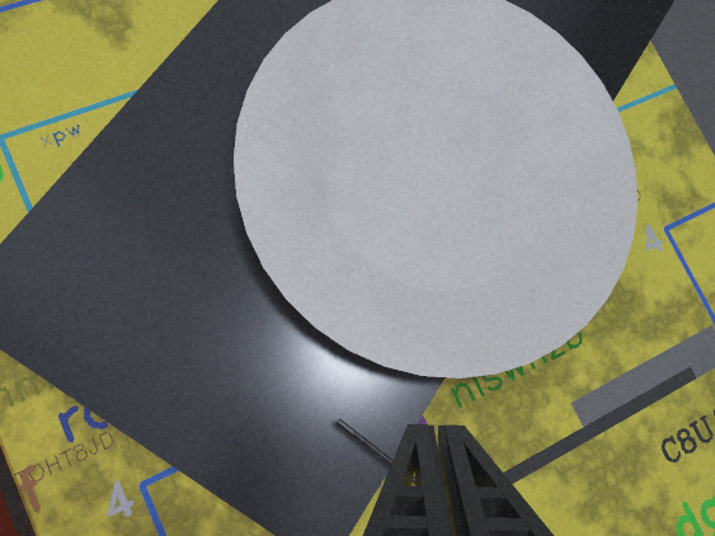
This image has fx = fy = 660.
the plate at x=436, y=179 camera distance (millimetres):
392
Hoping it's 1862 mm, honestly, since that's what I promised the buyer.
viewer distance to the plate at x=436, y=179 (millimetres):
392
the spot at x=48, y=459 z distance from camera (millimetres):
333
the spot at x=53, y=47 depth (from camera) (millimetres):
377
